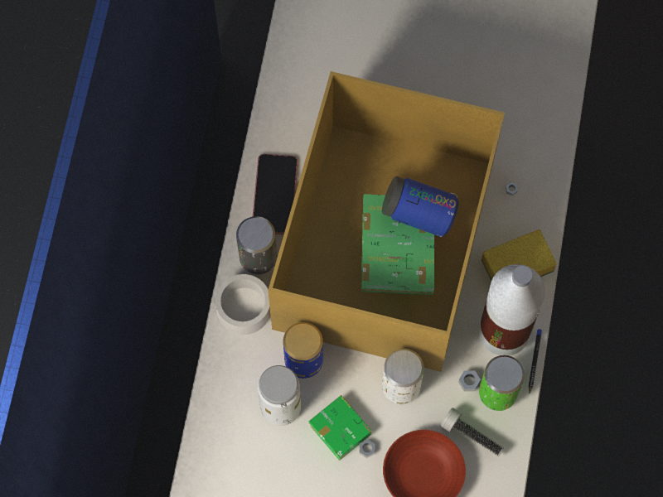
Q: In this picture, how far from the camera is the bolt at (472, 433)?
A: approximately 3.03 m
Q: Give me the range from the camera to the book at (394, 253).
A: approximately 3.05 m
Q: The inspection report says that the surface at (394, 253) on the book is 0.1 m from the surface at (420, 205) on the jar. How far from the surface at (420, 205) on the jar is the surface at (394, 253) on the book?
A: 0.1 m
